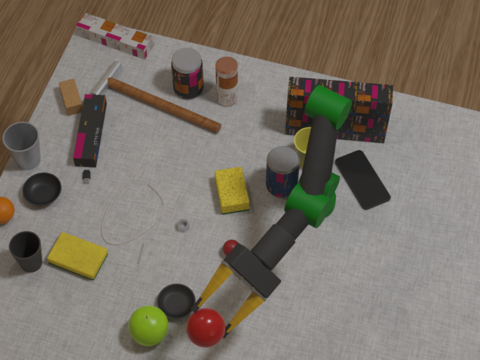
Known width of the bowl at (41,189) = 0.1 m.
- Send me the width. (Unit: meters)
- 0.1 m
